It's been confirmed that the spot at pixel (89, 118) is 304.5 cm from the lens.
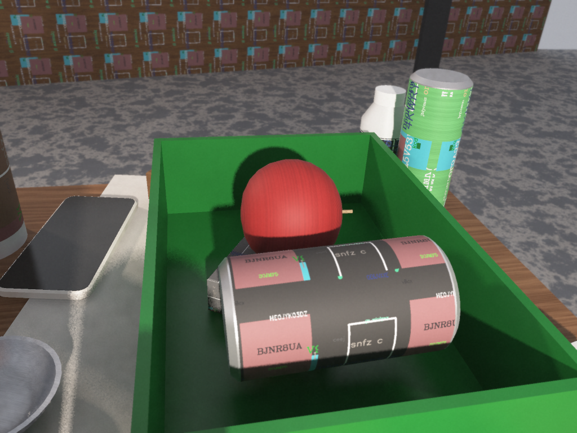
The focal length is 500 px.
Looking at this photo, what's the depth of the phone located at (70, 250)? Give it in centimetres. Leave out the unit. 41.8
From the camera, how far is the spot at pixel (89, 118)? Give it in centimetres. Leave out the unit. 304.5
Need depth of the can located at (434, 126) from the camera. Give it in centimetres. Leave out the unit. 44.7
